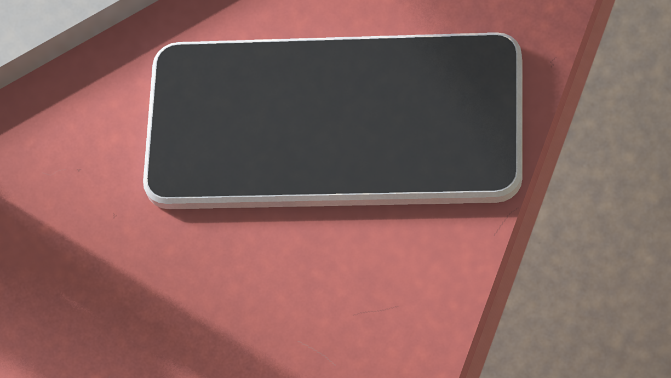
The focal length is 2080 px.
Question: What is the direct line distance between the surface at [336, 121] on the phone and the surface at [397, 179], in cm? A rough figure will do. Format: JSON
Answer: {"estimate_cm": 3}

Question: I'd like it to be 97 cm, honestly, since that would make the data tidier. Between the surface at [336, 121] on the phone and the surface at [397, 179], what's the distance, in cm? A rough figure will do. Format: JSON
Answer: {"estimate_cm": 3}

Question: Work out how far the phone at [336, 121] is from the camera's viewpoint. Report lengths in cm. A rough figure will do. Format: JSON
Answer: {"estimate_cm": 79}

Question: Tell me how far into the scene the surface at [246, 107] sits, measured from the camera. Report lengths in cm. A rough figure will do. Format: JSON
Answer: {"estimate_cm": 79}

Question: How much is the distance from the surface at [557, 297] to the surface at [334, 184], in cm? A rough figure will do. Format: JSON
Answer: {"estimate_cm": 88}

